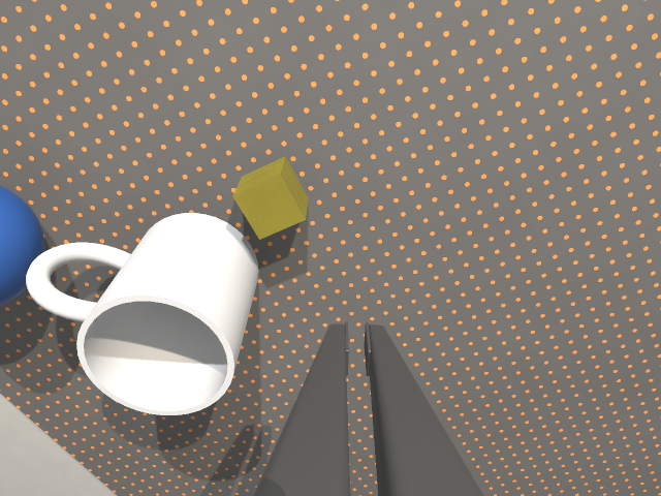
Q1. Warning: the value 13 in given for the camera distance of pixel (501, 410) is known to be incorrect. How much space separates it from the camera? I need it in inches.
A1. 14

